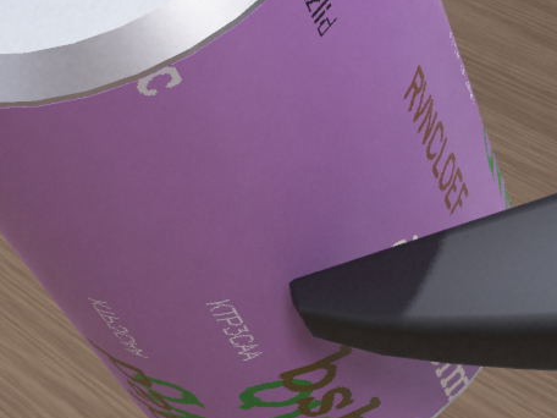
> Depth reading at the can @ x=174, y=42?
I'd estimate 19 cm.
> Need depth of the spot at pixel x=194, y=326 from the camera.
I'd estimate 23.5 cm.
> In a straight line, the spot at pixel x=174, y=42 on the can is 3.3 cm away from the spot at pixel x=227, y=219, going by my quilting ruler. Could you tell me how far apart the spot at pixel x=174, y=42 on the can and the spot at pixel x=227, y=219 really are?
It comes to 3.3 cm.
